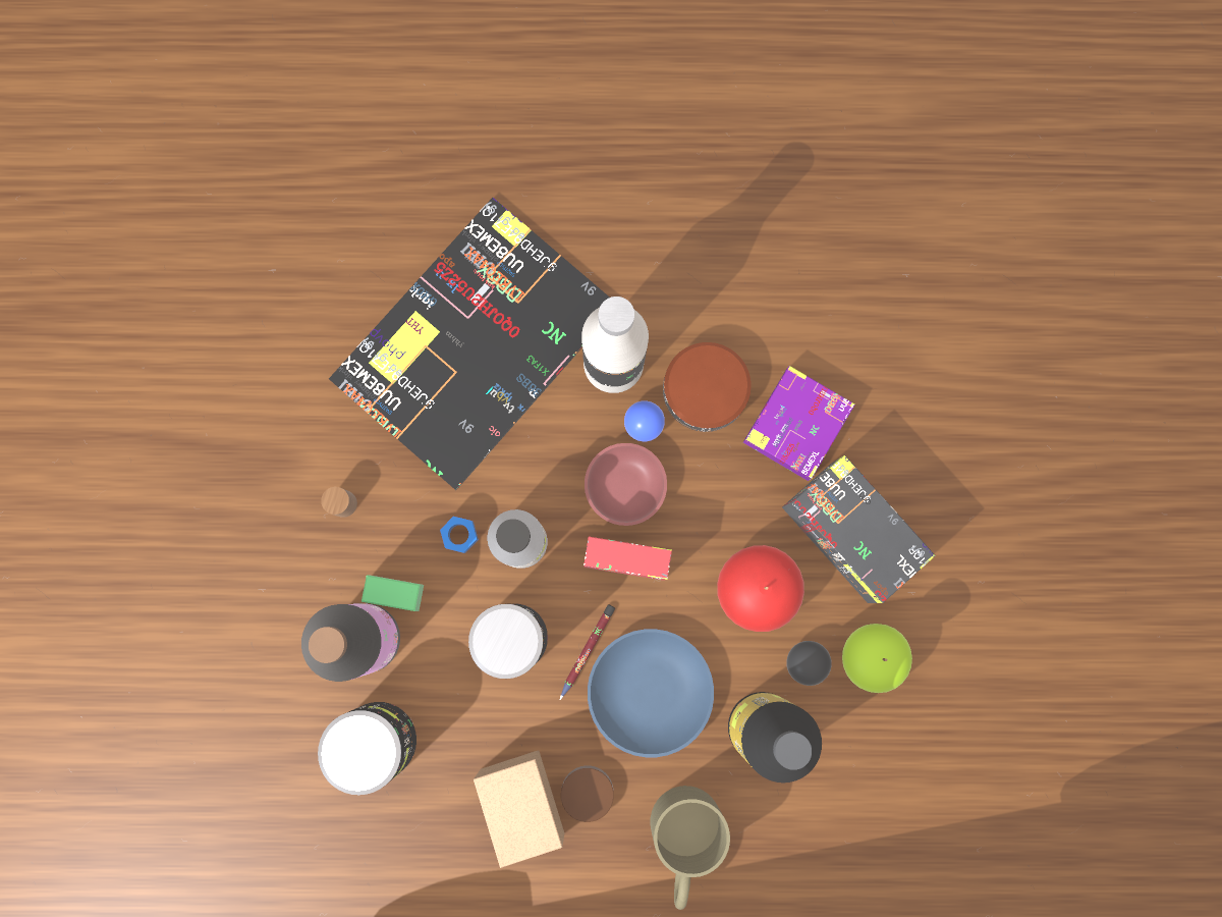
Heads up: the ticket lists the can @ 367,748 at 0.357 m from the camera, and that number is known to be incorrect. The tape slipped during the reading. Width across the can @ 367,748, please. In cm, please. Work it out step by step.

Distance from the camera ≈ 121.1 cm
Edges: (322, 771), (413, 725)
Span in the image = √((413 - 322)² + (771 - 725)²) = 102 px
Focal length ≈ 1330 px
Physical span = distance from the camera × span in the image / focal length = 121.1 × 102 / 1330 = 9.3 cm
